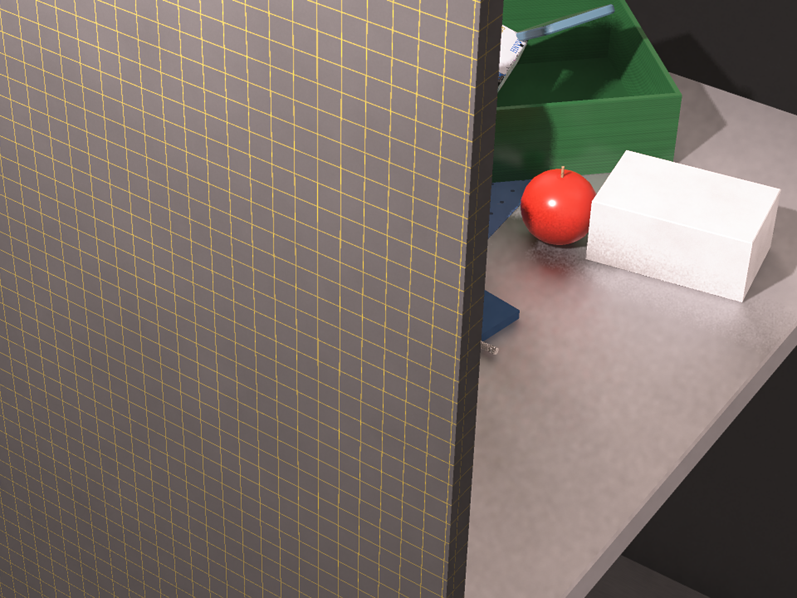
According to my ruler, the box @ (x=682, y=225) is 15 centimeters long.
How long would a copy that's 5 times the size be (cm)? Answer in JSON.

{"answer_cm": 75}

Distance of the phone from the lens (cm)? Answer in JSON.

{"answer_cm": 154}

